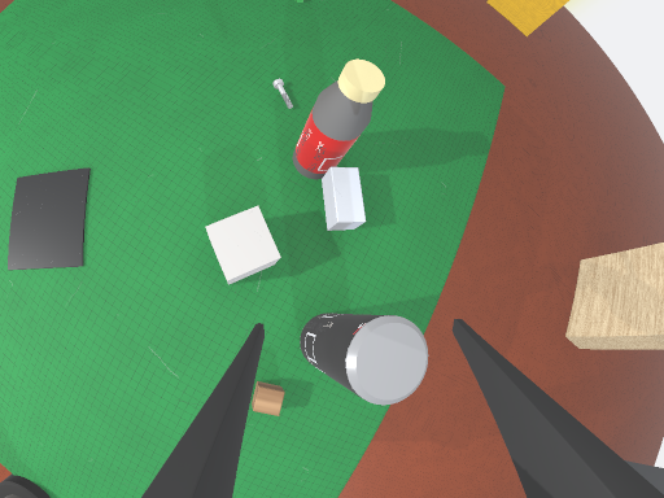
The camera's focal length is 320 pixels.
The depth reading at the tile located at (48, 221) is 23 cm.
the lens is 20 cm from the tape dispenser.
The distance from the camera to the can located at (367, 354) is 17 cm.
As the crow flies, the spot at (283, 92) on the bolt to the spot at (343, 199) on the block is 14 cm.
